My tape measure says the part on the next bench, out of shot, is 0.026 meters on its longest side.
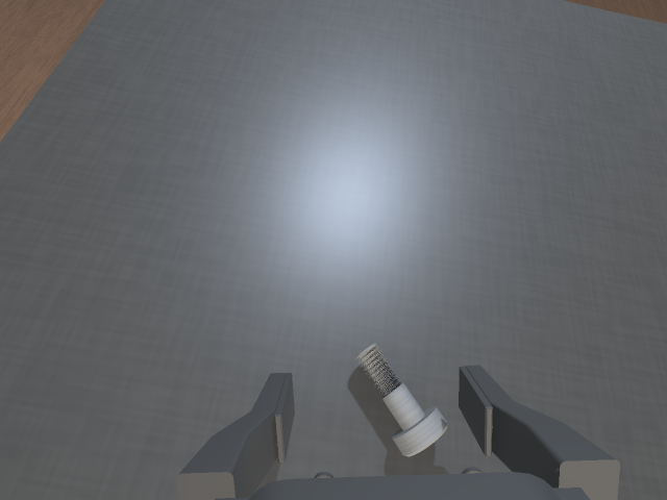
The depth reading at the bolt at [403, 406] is 0.16 meters.
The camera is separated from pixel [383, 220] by 0.22 meters.
